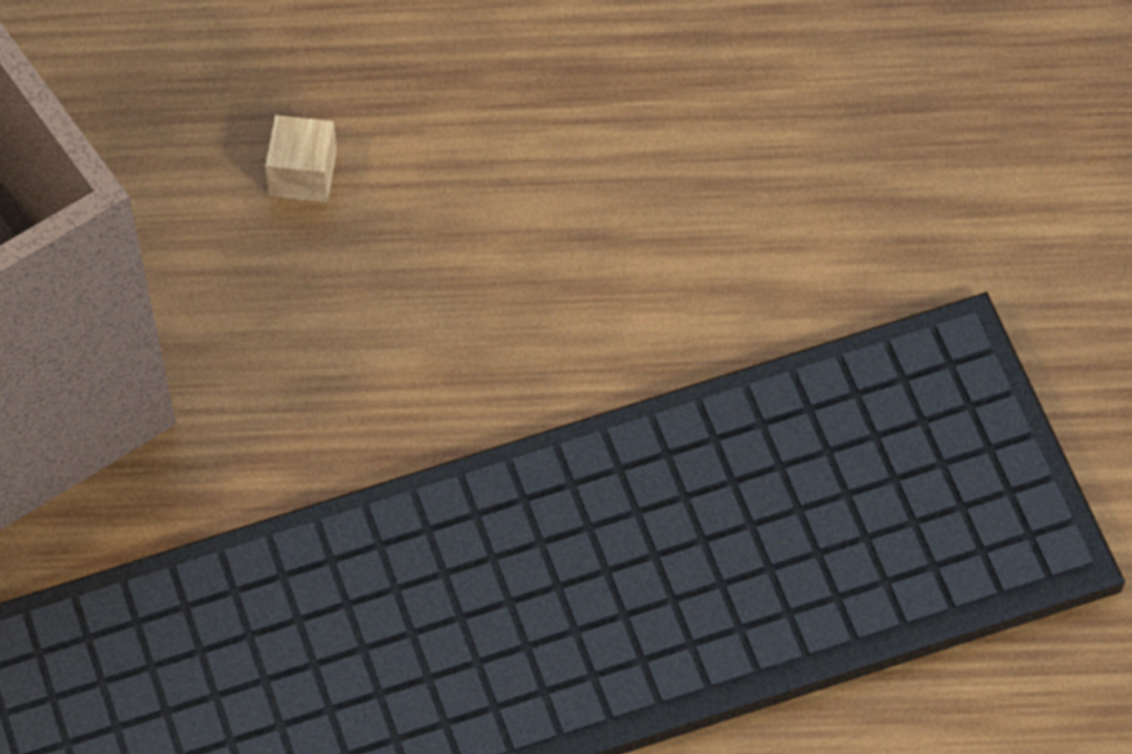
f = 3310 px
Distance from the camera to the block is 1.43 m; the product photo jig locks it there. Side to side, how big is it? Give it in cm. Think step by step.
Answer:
Distance = 143.0 cm, as given
Edge pixels: (268, 154), (334, 162)
Span in the image = √((334 − 268)² + (162 − 154)²) = 66 px
Actual span = distance × span in the image ÷ focal length = 143.0 × 66 ÷ 3310 = 2.9 cm
